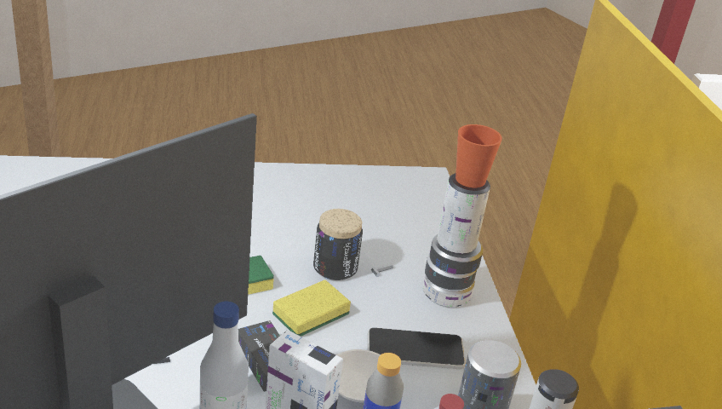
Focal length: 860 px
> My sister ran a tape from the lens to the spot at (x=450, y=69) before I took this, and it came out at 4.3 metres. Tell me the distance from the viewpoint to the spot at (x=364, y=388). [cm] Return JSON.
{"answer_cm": 124.9}
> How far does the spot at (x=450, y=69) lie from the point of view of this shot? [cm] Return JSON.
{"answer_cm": 430}
